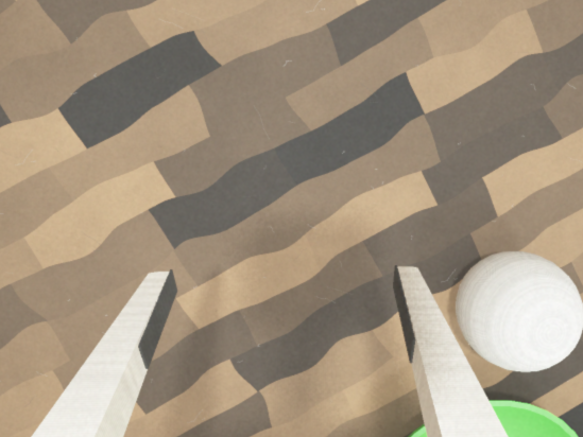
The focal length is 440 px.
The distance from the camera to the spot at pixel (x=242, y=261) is 9 inches.
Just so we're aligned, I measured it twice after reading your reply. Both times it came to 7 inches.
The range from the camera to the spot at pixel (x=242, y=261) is 7 inches.
